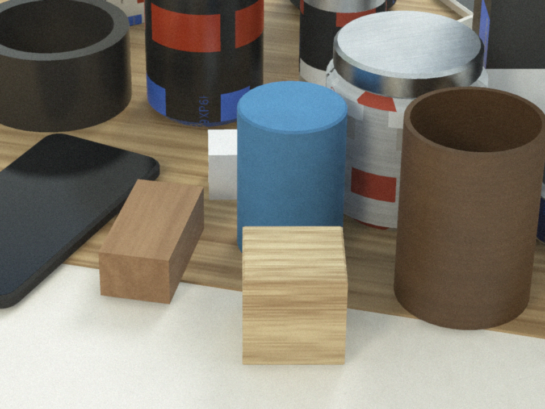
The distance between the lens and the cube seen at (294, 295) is 78.5 cm.
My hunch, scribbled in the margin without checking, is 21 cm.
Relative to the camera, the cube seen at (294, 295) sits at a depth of 78.5 cm.
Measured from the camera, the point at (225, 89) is 99 cm away.
